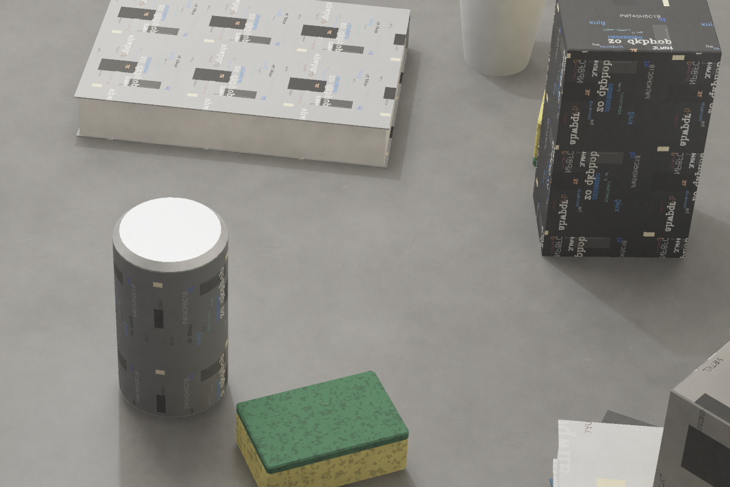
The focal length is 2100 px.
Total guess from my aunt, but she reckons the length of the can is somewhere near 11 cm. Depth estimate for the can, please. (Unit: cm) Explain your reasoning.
Physical size ≈ 13.3 cm
Edges: (170, 198), (170, 417)
Size in the image = 417 - 198 = 219 px
Distance = focal length × physical size / size in the image = 2100 × 13.3 / 219 = 127.5 cm
